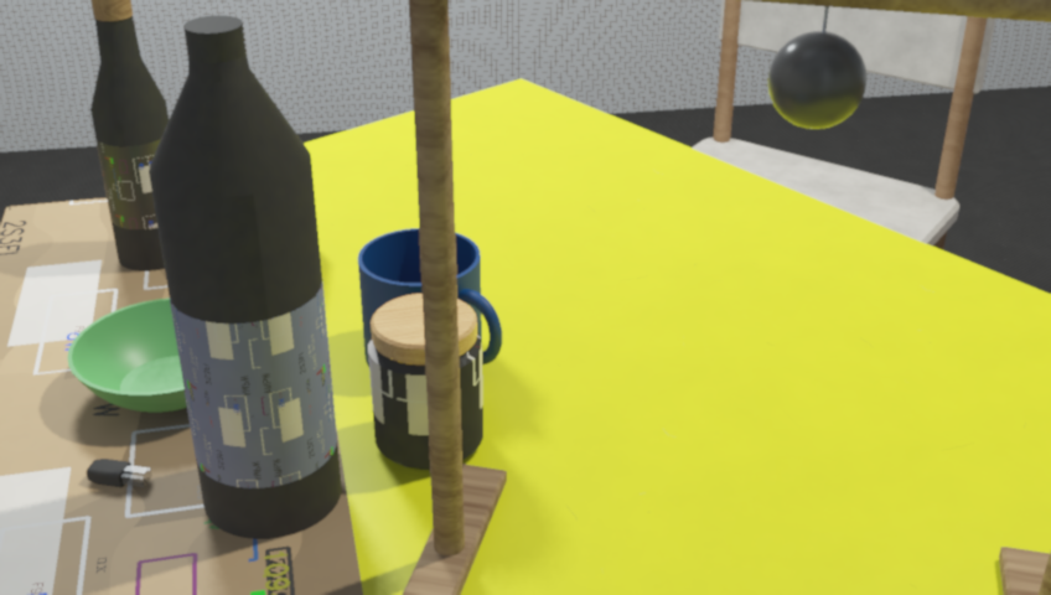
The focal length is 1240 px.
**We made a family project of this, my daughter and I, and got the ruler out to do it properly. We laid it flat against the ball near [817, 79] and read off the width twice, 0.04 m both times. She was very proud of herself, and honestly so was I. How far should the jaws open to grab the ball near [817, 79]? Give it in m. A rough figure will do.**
From what you told me, 0.04 m.

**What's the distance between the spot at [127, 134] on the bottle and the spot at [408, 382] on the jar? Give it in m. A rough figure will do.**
Straight line: 0.37 m.

